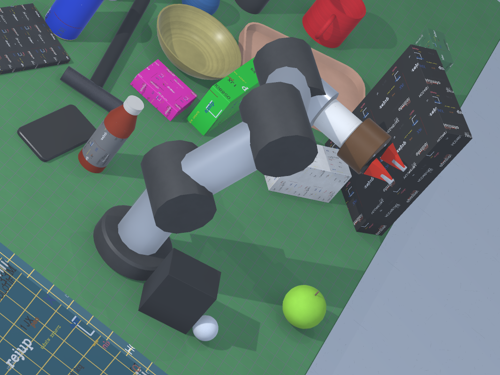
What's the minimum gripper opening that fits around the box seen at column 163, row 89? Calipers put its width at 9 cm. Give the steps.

True size = 9.0 cm (as stated)
There's nothing to calculate: the width is 9.0 cm.
